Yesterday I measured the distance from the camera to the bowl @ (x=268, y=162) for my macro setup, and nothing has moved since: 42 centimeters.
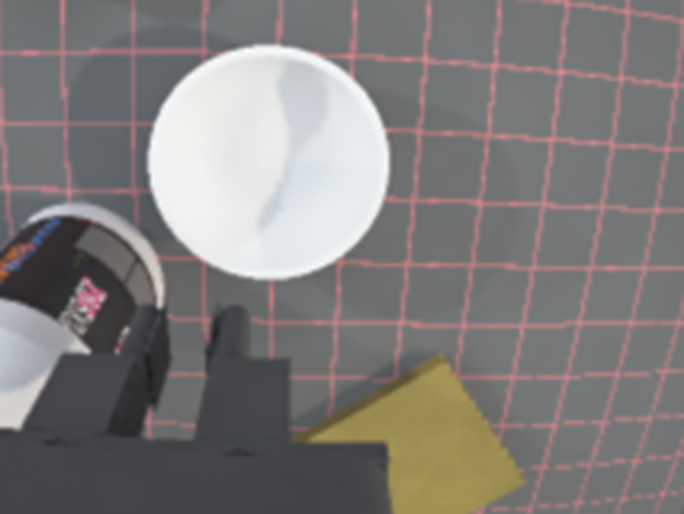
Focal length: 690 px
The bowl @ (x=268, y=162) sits 42 centimeters from the camera.
